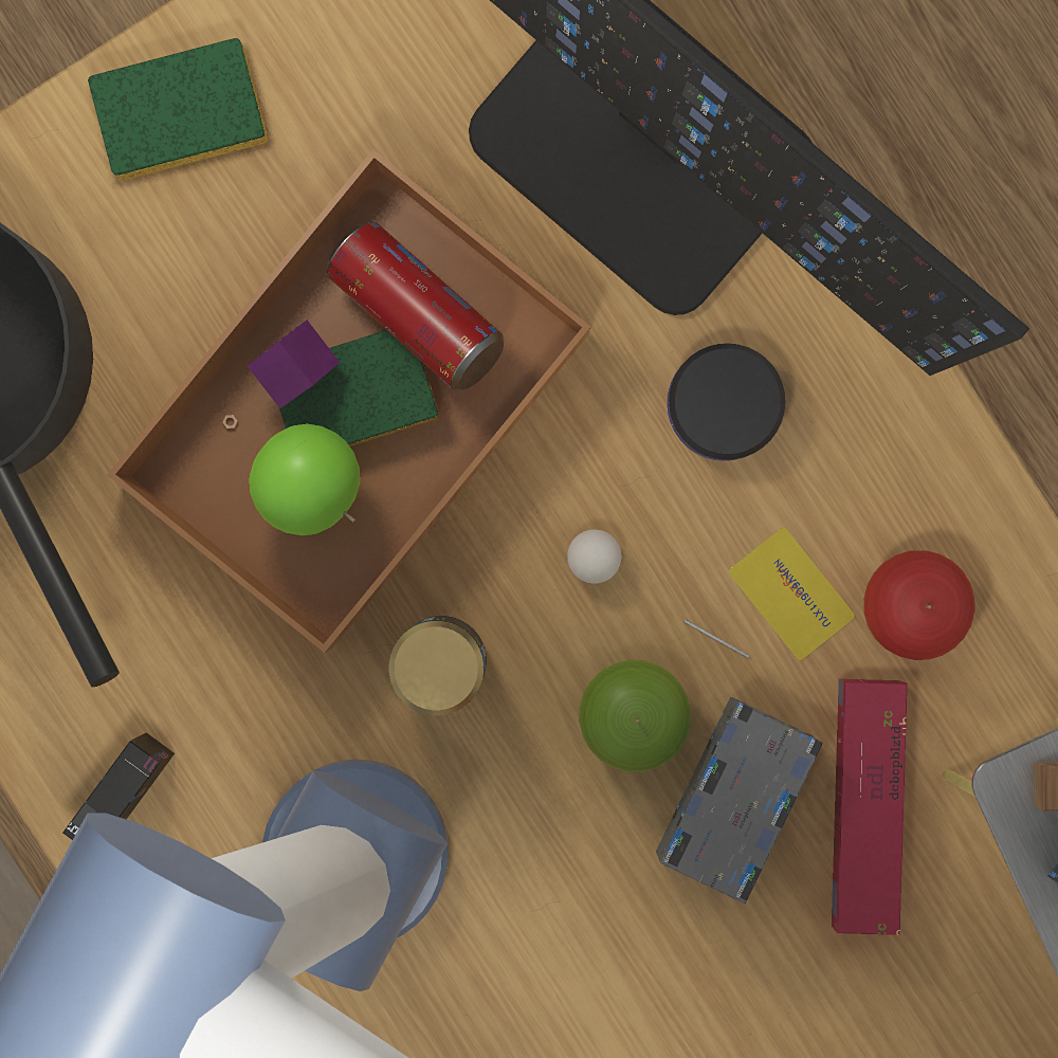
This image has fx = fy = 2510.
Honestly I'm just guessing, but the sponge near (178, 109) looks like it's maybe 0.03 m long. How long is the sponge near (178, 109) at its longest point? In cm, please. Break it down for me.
Distance ≈ 183.2 cm
Endpoints: (100, 129), (254, 89)
Span in pixels = √((254 - 100)² + (129 - 89)²) = 159 px
Physical span = distance · span in pixels / focal length = 183.2 · 159 / 2510 = 11.6 cm
